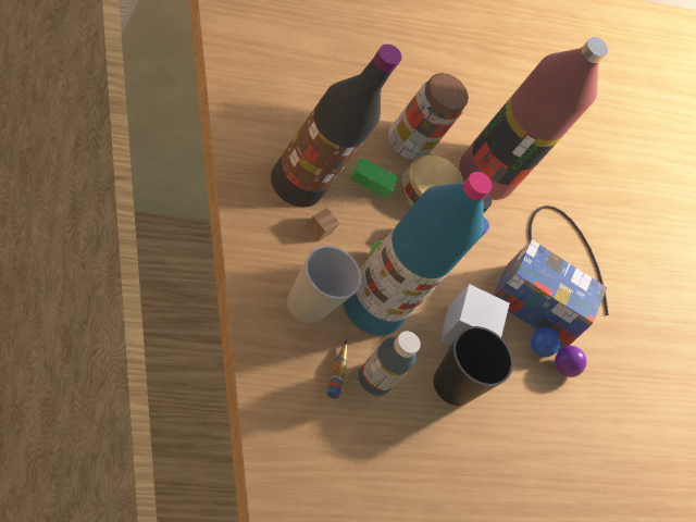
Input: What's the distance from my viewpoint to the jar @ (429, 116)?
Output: 8.3 ft
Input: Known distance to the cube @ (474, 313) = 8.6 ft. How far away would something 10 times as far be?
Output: 86 ft
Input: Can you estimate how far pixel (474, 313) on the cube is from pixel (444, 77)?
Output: 1.1 ft
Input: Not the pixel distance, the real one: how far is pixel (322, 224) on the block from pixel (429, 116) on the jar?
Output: 0.7 ft
